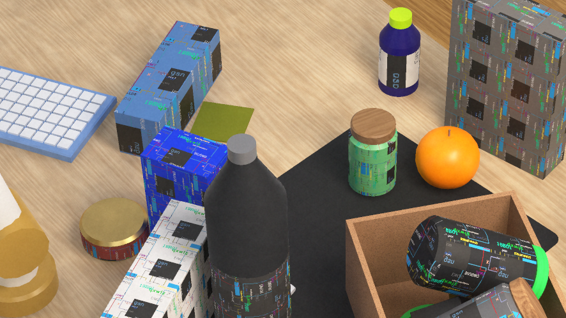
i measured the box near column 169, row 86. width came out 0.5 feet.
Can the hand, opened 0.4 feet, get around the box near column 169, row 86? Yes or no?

no

